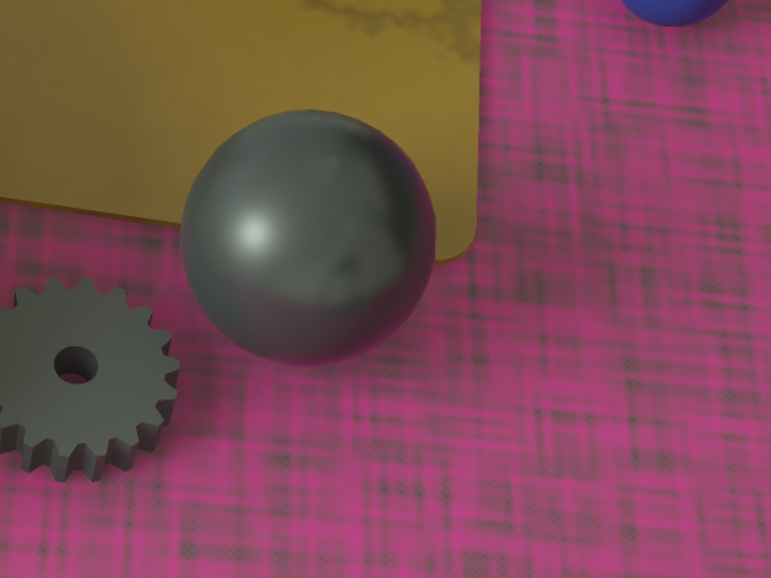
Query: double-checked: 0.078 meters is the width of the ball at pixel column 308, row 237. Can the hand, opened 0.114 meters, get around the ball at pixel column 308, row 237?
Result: yes
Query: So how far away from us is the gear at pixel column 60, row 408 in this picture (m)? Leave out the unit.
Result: 0.649
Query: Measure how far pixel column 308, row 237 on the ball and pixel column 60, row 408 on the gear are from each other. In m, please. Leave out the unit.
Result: 0.095
